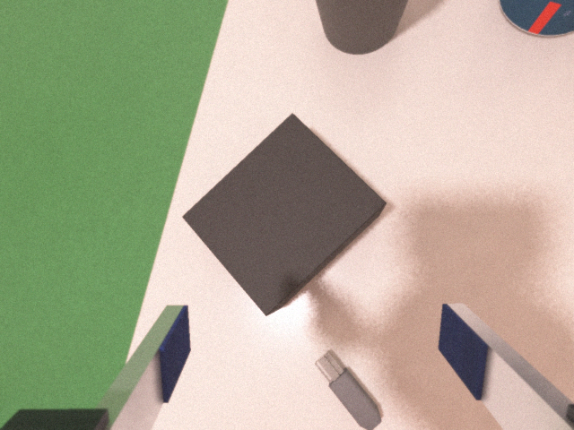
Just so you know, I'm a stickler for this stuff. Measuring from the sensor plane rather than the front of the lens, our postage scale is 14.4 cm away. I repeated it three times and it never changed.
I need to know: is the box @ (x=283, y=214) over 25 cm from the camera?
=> No.
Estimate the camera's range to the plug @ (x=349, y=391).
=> 21.8 cm.
